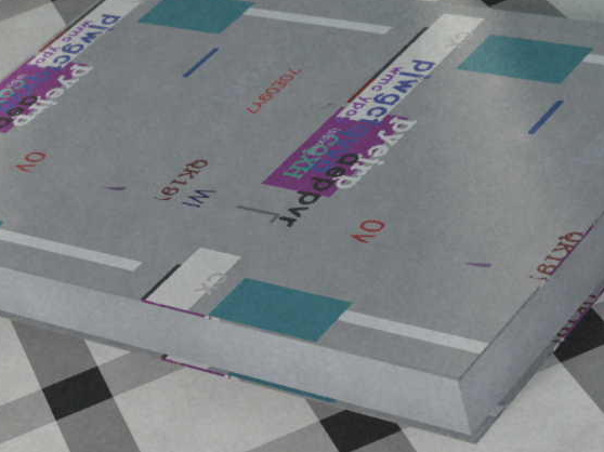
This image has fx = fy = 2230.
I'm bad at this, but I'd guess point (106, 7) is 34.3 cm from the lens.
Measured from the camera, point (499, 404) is 53.5 cm away.
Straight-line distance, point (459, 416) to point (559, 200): 7 cm.
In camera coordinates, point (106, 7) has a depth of 71.7 cm.
